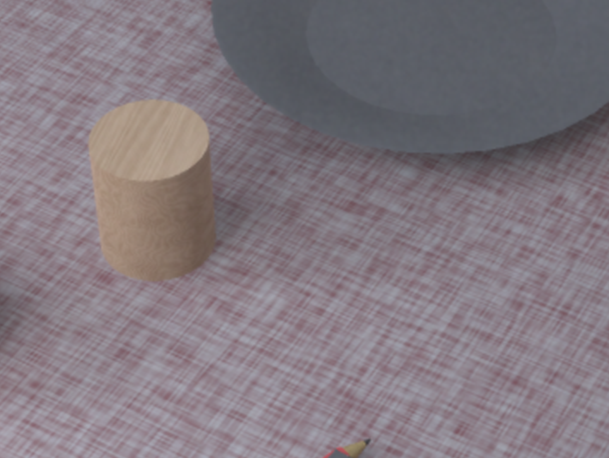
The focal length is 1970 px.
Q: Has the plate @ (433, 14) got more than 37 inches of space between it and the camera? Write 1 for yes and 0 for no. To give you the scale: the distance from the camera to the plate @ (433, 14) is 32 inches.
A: 0.
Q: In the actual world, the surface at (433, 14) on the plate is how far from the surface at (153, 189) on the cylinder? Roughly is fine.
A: 7 inches.
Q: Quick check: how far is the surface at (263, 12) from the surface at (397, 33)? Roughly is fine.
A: 2 inches.
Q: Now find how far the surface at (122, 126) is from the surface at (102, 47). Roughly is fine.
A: 5 inches.
